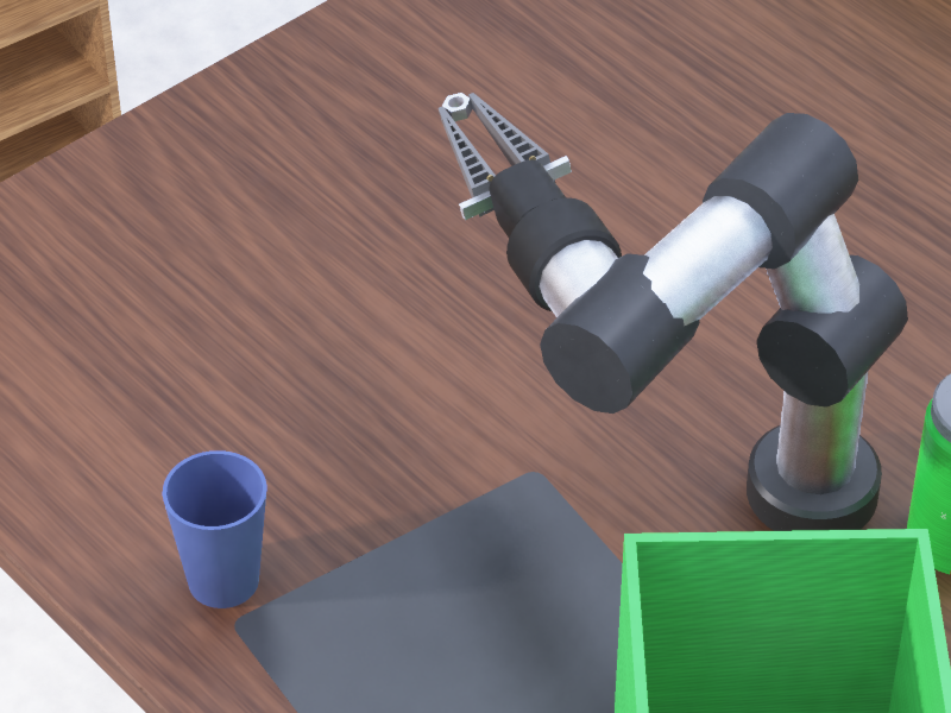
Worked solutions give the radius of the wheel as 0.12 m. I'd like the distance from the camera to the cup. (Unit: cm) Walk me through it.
Real span ≈ 6.5 cm
Edge pixels: (172, 529), (263, 529)
Span in pixels = 263 - 172 = 91 px
Focal length ≈ 2960 px
Distance = focal length · real span / span in pixels = 2960 · 6.5 / 91 = 211.4 cm
